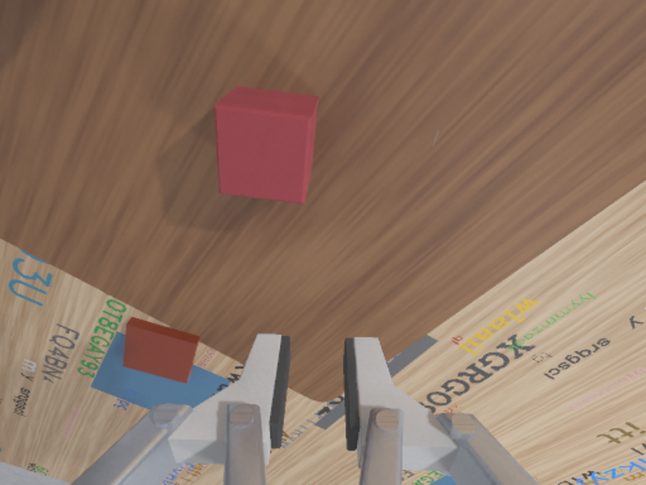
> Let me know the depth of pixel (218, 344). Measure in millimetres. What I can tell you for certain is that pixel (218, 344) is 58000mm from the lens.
Roughly 292mm. The 58000mm figure must have the wrong number or unit.
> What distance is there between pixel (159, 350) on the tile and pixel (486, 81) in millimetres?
That's roughly 283mm.
